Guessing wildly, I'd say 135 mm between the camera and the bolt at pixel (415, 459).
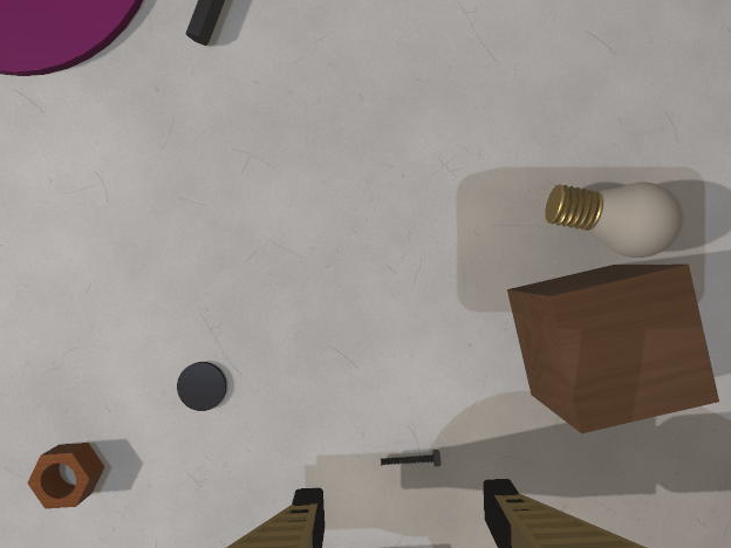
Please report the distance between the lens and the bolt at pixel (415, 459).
Approximately 171 mm.
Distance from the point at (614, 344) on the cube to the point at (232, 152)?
Approximately 143 mm.
